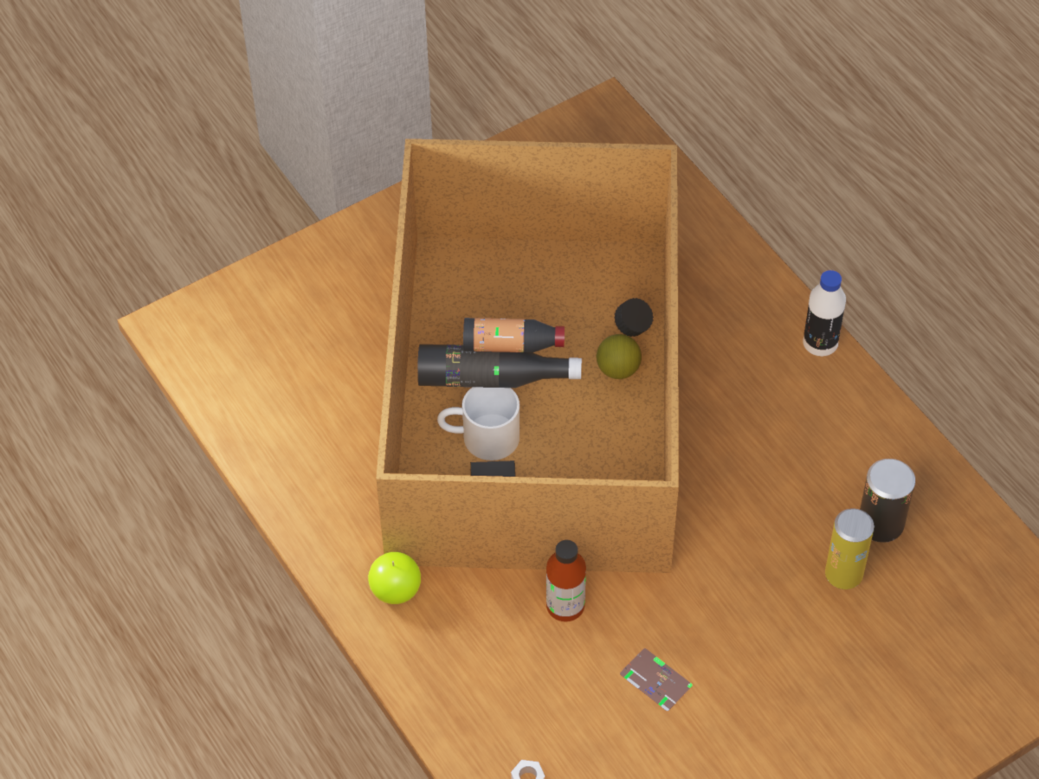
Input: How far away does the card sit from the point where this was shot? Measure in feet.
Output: ~10.3 feet
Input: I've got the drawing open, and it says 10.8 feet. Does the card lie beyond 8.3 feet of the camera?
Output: Yes
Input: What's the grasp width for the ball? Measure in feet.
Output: ~0.2 feet
